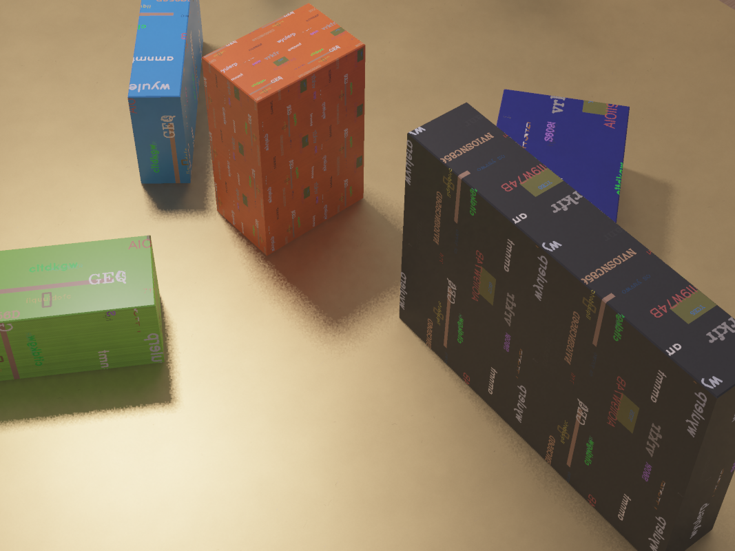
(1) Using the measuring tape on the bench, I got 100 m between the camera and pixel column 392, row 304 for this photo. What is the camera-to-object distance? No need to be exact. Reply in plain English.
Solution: 100 m can't be right. It looks like about 102 cm.
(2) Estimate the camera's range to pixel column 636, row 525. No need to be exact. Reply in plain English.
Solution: 87 cm, roughly.
